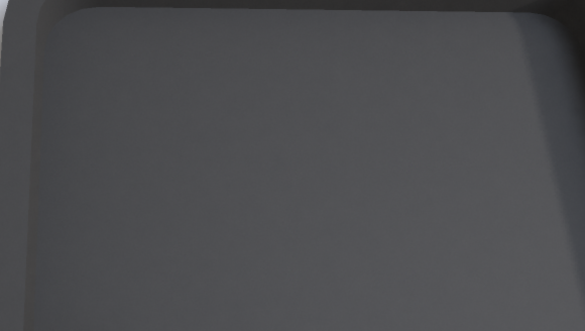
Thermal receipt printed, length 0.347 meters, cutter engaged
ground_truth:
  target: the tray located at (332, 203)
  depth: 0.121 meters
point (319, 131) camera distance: 0.126 meters
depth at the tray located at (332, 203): 0.121 meters
